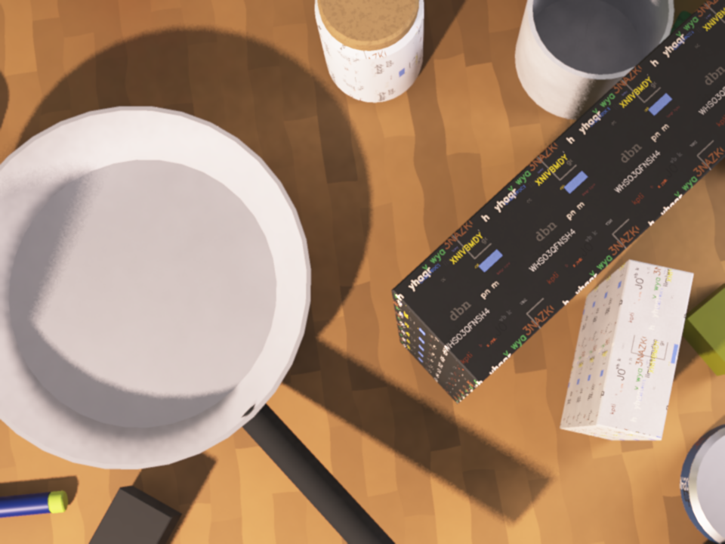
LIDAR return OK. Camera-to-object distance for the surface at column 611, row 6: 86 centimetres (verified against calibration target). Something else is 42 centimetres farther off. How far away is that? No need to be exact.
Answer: Going by the figure you gave, it's 128 centimetres.
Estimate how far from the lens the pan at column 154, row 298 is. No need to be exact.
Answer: The distance from the camera to the pan at column 154, row 298 is 85 centimetres.
